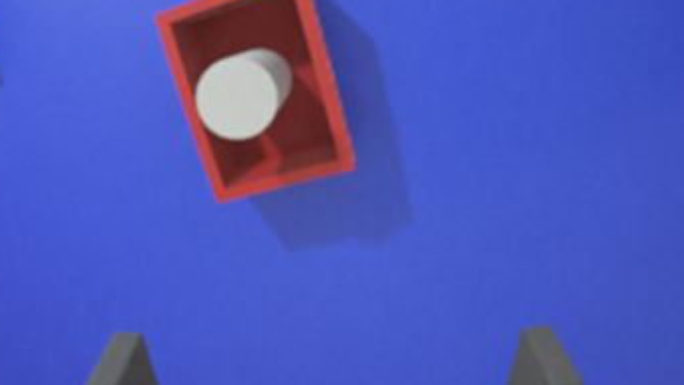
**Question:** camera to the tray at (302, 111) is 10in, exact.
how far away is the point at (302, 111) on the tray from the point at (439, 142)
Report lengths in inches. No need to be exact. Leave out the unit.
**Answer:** 3

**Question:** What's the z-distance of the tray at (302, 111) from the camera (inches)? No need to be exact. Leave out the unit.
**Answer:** 10

